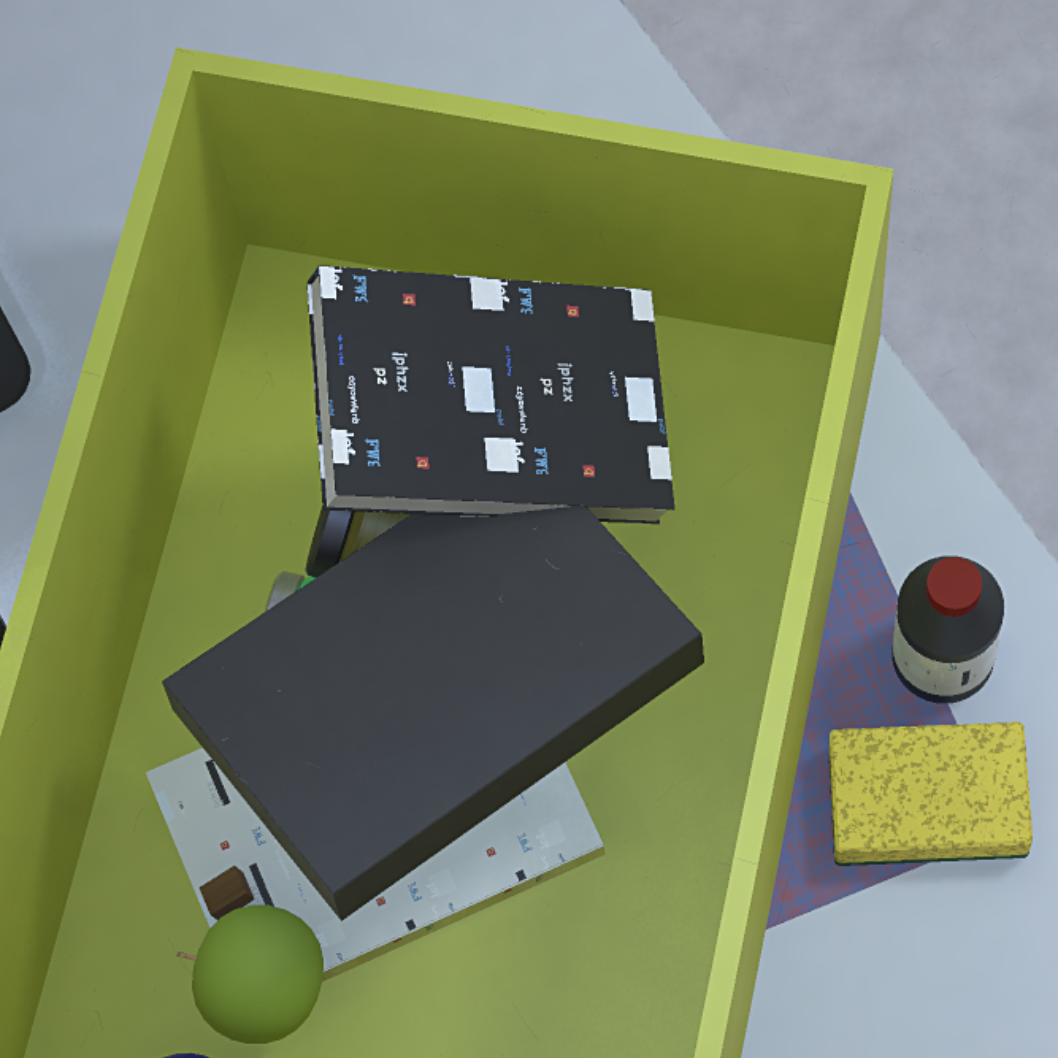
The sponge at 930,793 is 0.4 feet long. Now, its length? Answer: 0.4 feet.
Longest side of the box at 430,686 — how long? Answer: ~0.9 feet.
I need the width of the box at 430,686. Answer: ~0.6 feet.
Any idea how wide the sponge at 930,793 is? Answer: ~0.3 feet.
